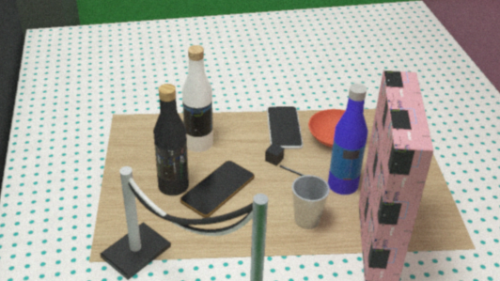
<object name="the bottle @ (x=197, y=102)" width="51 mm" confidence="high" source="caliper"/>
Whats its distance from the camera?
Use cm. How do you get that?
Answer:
Real span = 5.1 cm (from the question)
Edges: (182, 99), (211, 98)
Span in the image = sqrt((211 - 182)^2 + (99 - 98)^2) = 29 px
Focal length ≈ 650 px
Depth = focal length * real span / span in the image = 650 * 5.1 / 29 = 114.3 cm
